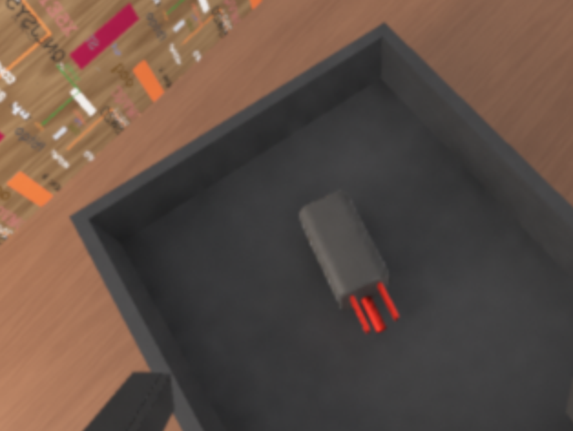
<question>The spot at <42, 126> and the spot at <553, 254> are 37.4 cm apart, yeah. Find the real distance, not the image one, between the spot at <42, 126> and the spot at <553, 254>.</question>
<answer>37.4 cm</answer>
